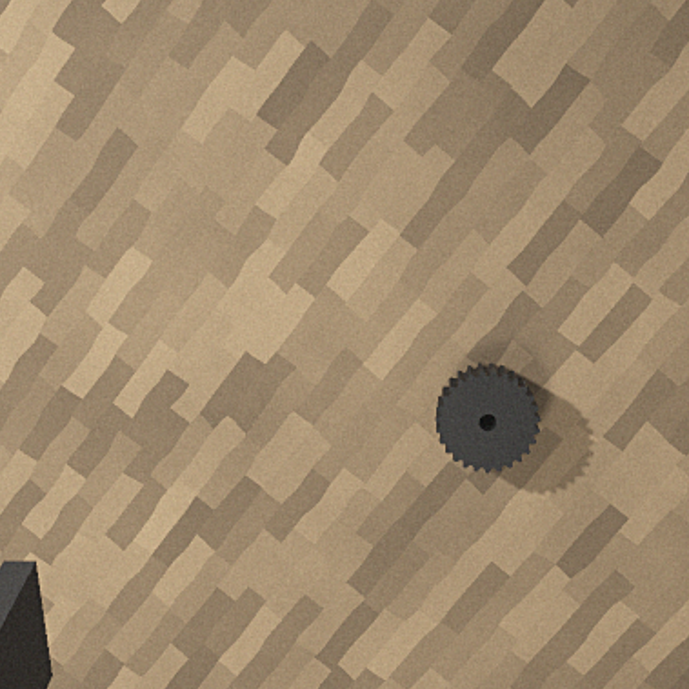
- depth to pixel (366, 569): 31.2 centimetres
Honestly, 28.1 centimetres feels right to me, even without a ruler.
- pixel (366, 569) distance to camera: 31.2 centimetres
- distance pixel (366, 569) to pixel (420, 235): 11.1 centimetres
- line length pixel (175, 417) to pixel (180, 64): 11.1 centimetres
